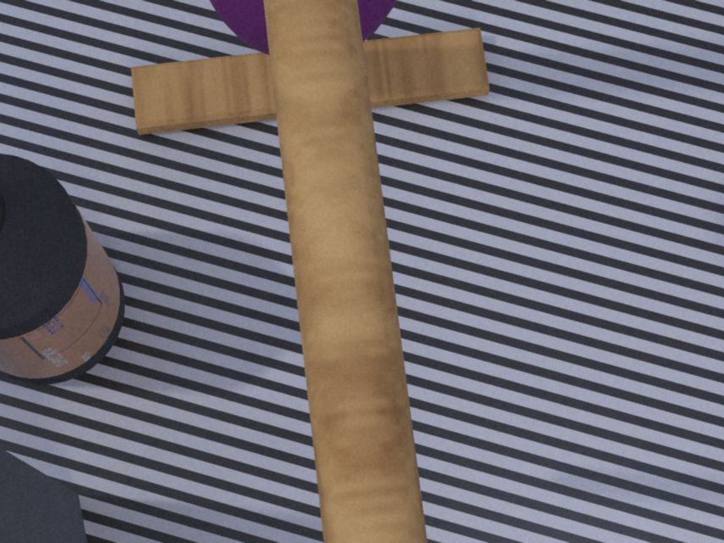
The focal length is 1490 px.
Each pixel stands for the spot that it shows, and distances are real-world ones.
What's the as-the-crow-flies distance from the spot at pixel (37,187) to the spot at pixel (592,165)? 0.257 m
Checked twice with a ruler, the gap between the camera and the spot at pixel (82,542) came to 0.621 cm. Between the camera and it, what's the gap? Roughly 0.621 m. The 0.621 cm figure must have the wrong number or unit.
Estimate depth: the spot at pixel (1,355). 0.588 m
